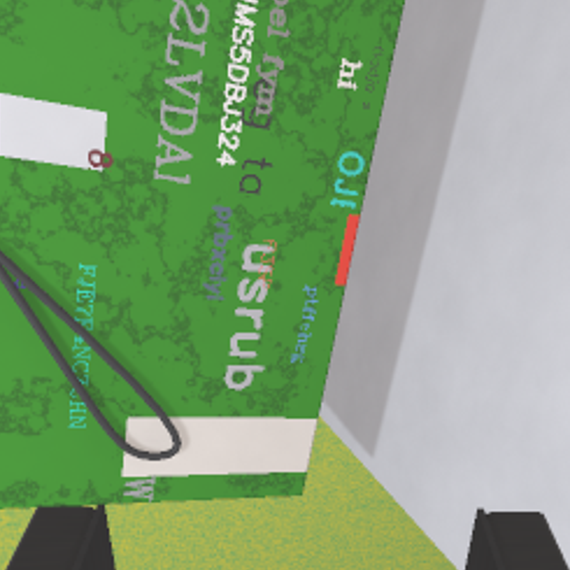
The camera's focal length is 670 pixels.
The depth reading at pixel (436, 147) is 51.7 centimeters.
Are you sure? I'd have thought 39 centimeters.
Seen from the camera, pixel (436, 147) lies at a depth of 51.7 centimeters.
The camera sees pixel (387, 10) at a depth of 40.7 centimeters.
